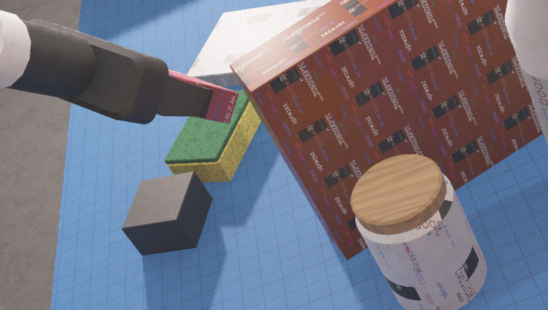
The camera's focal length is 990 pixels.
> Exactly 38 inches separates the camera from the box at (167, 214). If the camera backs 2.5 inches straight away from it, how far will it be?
40.5 inches
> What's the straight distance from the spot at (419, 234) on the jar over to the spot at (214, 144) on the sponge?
13.7 inches
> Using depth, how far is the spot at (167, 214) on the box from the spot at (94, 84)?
11.3 inches
